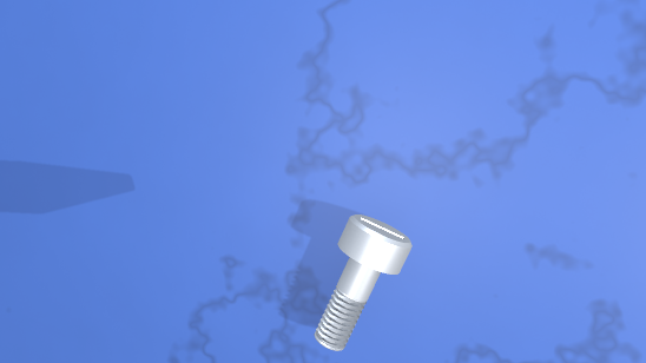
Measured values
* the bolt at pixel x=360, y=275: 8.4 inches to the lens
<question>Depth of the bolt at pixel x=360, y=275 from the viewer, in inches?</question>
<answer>8.4 inches</answer>
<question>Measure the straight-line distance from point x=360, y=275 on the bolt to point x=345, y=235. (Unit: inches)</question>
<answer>0.7 inches</answer>
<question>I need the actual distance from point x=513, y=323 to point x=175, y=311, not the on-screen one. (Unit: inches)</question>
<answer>6.6 inches</answer>
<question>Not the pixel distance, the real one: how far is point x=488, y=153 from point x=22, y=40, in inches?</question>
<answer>9.3 inches</answer>
